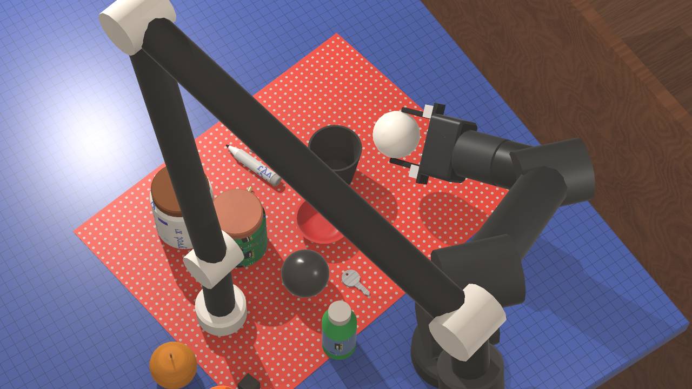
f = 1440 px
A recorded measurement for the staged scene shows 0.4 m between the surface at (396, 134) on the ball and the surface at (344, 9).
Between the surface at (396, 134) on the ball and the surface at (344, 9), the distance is 0.4 m.
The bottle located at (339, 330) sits 2.2 m from the camera.
